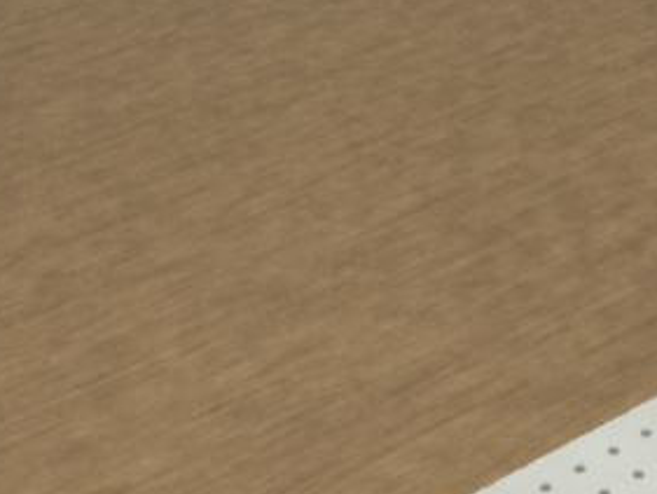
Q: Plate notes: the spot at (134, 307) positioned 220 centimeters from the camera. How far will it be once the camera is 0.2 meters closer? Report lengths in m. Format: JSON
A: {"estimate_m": 2}
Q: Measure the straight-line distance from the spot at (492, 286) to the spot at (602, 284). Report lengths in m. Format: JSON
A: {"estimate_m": 0.2}
